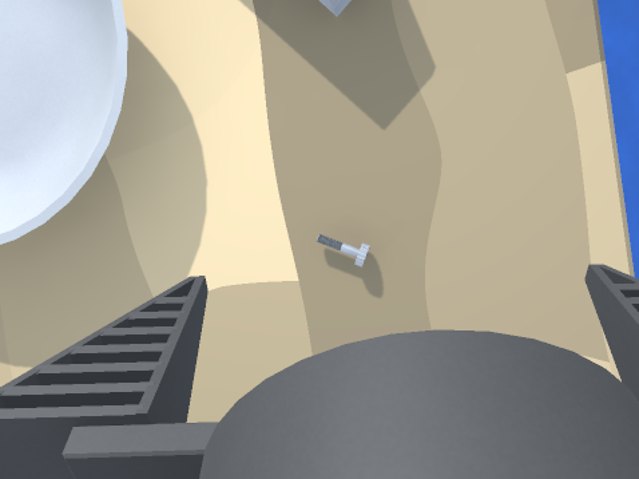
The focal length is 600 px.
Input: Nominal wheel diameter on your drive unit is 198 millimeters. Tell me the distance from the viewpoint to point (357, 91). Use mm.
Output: 184 millimeters
